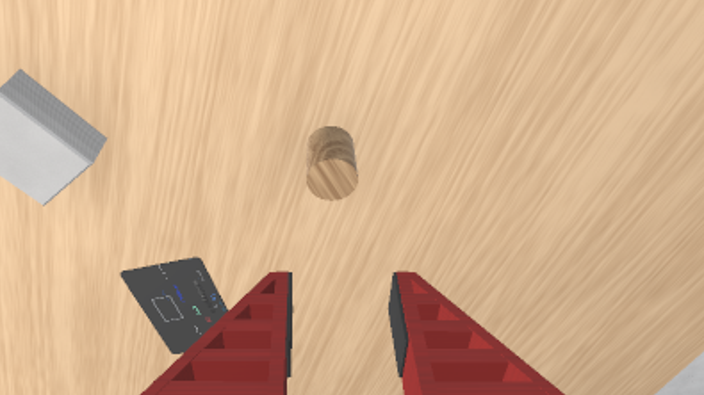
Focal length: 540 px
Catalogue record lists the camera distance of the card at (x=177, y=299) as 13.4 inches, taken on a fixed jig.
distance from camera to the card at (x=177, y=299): 13.4 inches.
